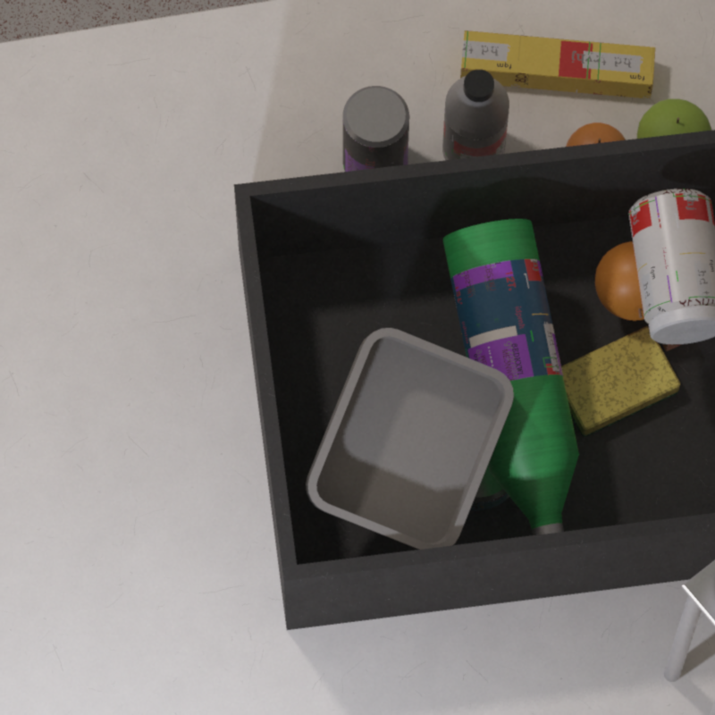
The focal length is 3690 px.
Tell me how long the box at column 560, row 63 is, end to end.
Approximately 0.2 m.
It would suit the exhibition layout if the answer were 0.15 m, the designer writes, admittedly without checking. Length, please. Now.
close to 0.2 m
